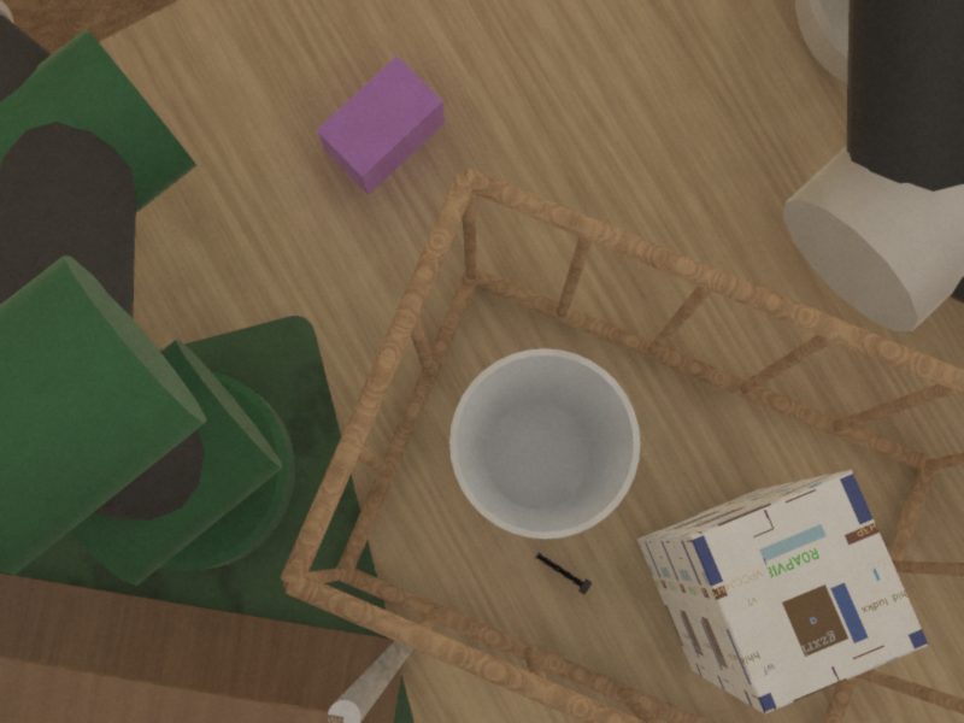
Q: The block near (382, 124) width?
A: roughly 6 centimetres
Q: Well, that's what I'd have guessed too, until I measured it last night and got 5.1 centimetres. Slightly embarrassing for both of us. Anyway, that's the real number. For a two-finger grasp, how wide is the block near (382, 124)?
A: 5.1 centimetres
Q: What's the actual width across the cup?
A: roughly 7.3 centimetres
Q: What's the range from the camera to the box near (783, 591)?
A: roughly 44.2 centimetres
